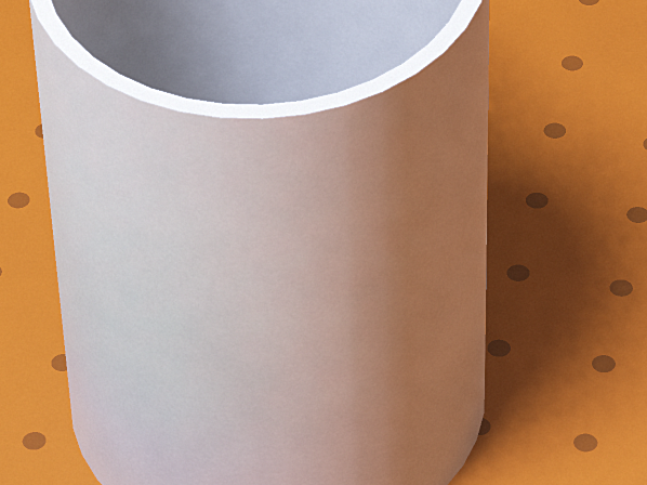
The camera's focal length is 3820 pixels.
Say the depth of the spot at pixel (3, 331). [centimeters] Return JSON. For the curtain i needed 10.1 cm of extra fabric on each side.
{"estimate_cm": 70.2}
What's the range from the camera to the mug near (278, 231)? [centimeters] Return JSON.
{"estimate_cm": 60.6}
